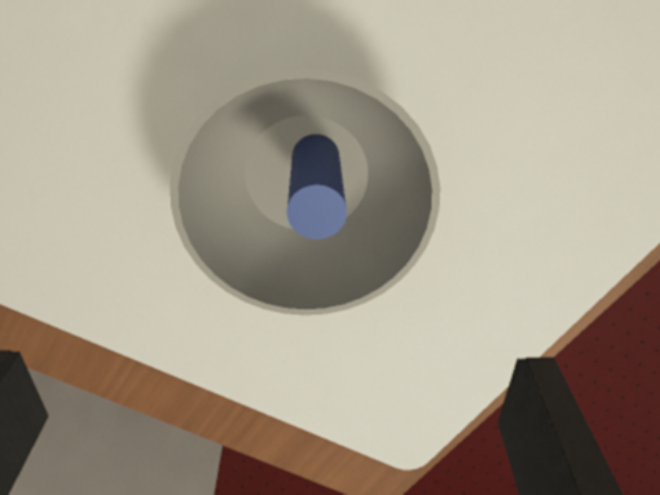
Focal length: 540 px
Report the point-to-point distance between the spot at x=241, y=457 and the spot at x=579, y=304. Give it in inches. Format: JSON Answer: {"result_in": 48.4}
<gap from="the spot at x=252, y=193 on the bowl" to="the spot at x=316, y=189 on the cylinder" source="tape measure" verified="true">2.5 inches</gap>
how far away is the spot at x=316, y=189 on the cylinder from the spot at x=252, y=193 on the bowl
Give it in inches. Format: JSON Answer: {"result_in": 2.5}
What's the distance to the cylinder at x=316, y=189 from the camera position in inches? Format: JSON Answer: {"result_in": 6.8}
